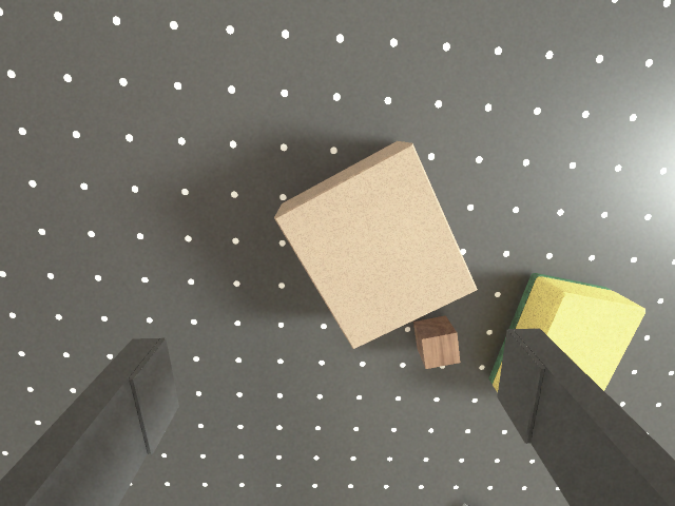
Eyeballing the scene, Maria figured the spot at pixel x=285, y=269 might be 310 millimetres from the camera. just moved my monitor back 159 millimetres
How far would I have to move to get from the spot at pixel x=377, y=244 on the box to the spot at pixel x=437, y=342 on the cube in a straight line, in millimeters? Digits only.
92
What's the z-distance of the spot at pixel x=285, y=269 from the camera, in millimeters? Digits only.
259
